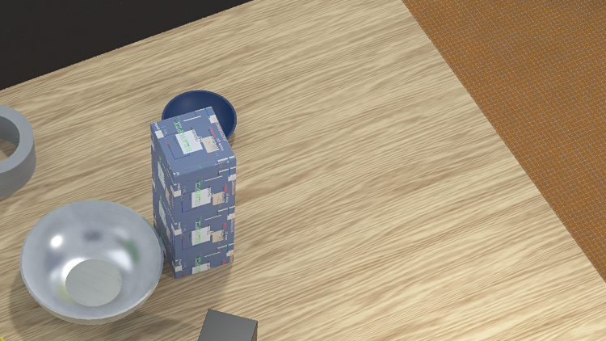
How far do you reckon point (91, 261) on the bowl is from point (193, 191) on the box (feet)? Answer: ~0.7 ft
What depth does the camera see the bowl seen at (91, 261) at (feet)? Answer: ~7.2 ft
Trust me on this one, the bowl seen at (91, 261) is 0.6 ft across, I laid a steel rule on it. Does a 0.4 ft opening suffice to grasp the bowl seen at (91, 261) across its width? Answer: no
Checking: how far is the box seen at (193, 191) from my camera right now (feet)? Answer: ~7.4 ft
